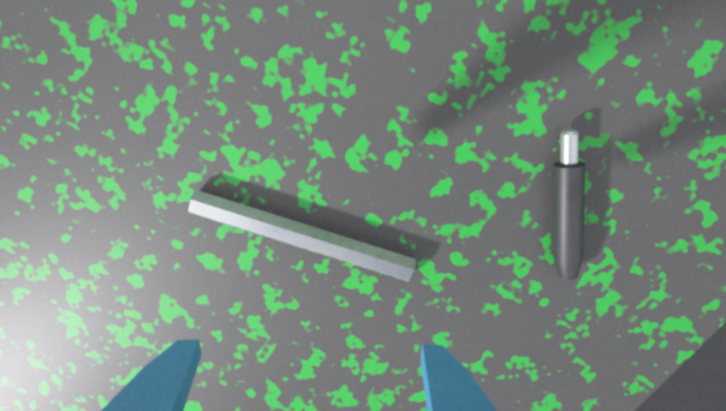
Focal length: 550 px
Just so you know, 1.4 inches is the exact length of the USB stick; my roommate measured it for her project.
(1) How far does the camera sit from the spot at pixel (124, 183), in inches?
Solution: 7.8 inches
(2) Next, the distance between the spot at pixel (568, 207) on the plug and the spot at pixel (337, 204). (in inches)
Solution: 3 inches
